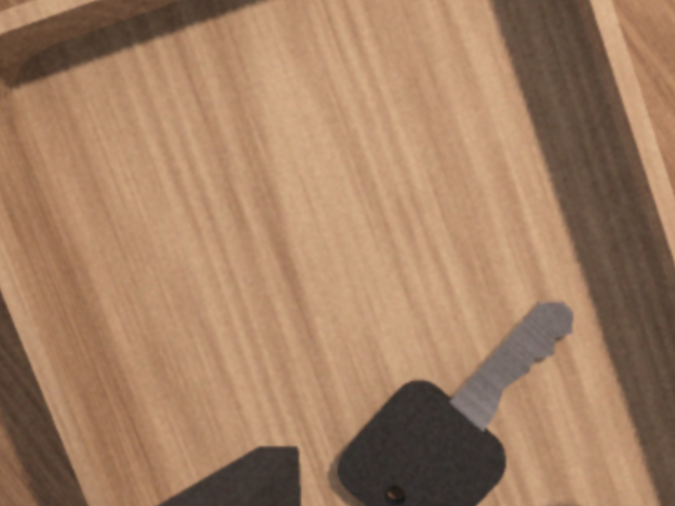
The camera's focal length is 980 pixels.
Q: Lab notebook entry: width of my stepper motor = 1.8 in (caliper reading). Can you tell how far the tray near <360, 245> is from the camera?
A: 7.1 in
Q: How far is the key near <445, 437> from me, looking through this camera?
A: 7.1 in
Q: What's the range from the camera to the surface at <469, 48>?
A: 6.8 in
